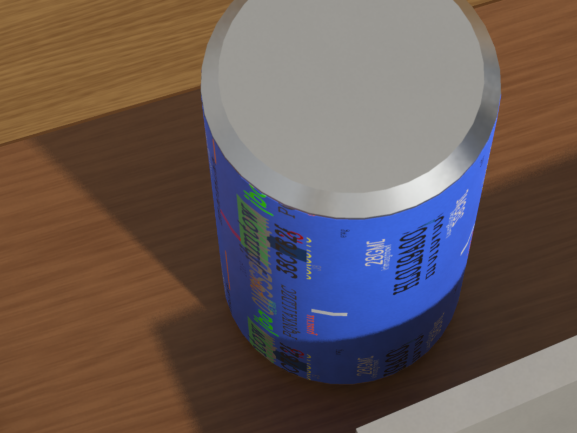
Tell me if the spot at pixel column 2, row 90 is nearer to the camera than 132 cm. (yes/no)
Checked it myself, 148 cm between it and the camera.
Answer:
No.
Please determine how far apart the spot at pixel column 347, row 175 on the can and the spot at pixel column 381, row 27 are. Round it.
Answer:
3 cm.
